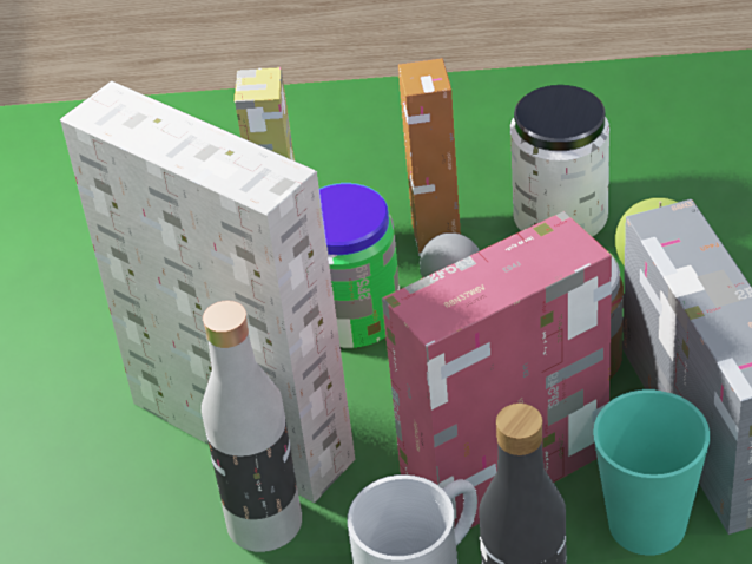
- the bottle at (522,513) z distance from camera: 114.7 centimetres
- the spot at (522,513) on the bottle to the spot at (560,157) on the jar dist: 44 centimetres
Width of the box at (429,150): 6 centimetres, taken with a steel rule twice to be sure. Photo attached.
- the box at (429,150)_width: 6 centimetres
